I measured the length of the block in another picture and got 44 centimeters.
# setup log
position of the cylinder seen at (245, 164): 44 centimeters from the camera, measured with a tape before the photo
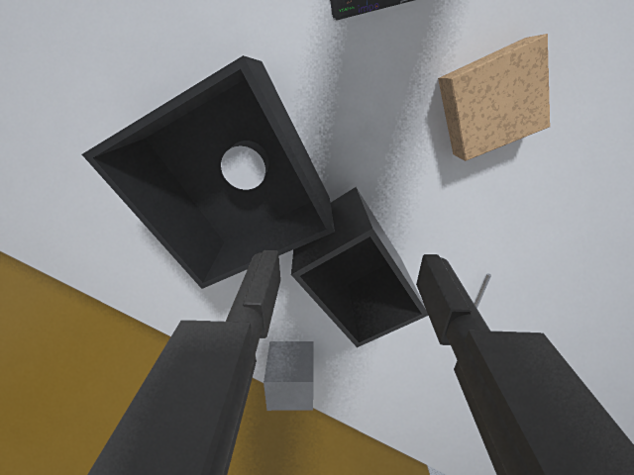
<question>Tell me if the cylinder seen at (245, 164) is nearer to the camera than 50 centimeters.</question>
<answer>yes</answer>
